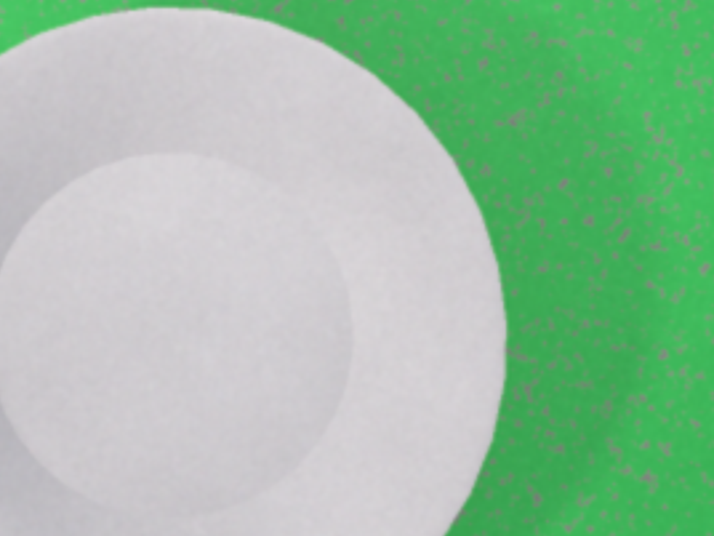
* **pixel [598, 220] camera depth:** 44.1 cm
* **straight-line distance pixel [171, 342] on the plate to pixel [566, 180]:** 11.6 cm
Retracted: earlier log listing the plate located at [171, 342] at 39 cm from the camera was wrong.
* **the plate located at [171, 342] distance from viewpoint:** 42.4 cm
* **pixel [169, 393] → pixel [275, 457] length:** 3.4 cm
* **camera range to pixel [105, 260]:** 42 cm
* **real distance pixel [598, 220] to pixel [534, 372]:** 4.5 cm
